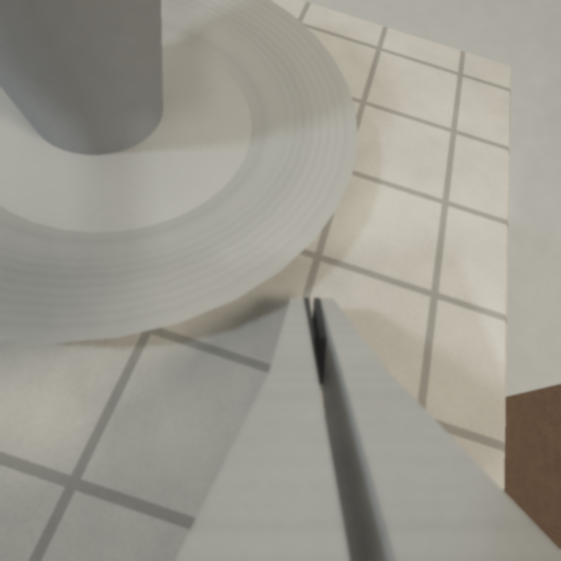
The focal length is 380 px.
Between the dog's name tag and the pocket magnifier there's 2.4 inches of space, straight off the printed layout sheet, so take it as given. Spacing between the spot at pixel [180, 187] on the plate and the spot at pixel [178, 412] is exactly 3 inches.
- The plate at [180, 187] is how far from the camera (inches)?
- ~5 inches
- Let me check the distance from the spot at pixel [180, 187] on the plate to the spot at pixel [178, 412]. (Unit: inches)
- 3 inches
